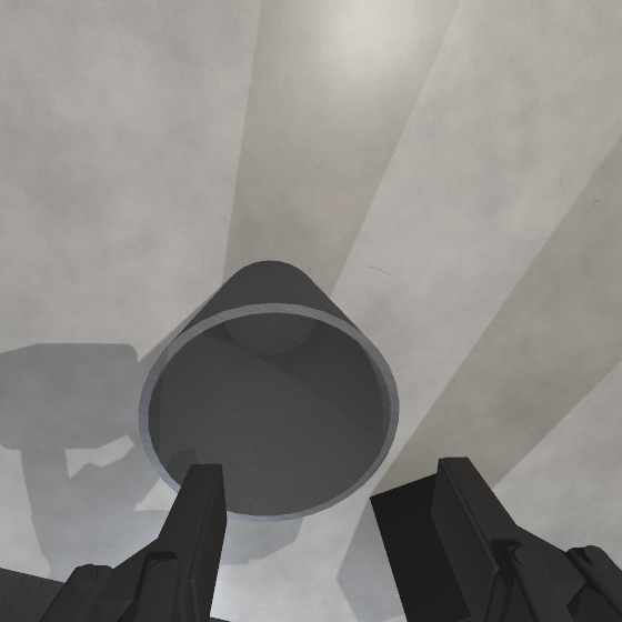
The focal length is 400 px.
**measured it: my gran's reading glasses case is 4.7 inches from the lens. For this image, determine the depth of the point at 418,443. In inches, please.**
Approx. 11 inches

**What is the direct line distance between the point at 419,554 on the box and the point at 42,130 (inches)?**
Approx. 12.2 inches

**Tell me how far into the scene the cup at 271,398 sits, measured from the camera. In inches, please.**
Approx. 8.1 inches

